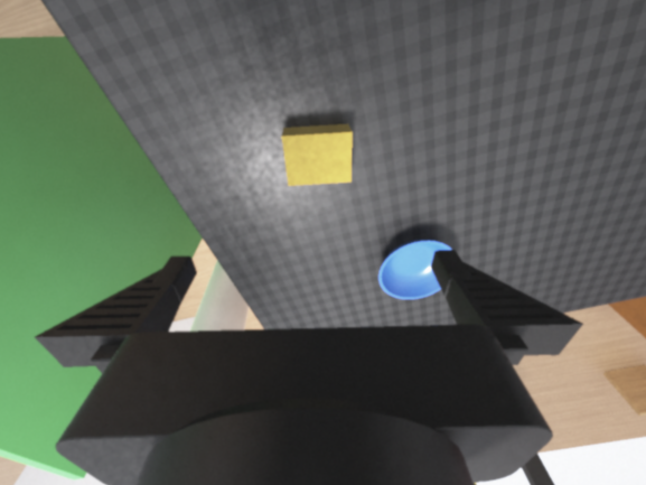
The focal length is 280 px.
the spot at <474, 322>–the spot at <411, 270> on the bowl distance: 279 mm
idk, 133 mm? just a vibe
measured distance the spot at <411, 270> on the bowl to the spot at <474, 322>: 279 mm
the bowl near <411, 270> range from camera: 365 mm
